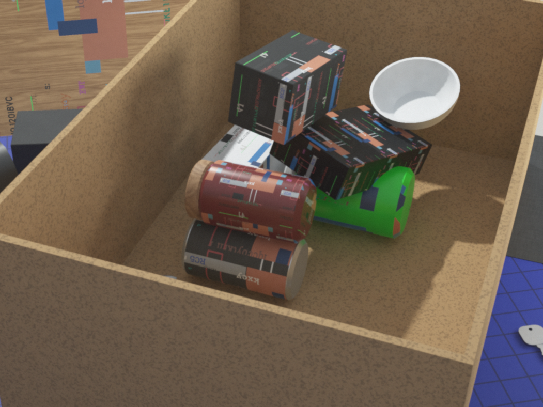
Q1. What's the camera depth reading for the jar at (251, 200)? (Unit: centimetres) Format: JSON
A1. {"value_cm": 95.1}

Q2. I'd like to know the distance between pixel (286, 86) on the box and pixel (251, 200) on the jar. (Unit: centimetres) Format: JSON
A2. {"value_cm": 11.9}

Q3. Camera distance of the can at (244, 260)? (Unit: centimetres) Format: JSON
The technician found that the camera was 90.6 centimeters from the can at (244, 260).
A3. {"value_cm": 90.6}

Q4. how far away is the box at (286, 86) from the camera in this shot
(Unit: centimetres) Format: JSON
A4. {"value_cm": 88.4}

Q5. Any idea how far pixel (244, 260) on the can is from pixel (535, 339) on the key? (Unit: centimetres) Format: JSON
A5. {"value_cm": 28.1}

